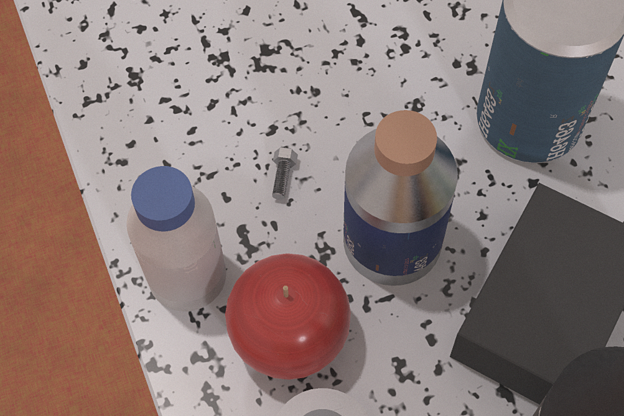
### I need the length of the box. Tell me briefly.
Approximately 4.3 inches.

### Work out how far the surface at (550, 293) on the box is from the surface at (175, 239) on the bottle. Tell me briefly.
About 7.9 inches apart.

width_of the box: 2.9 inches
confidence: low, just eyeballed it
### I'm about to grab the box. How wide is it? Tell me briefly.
I'd put it at 2.7 inches.

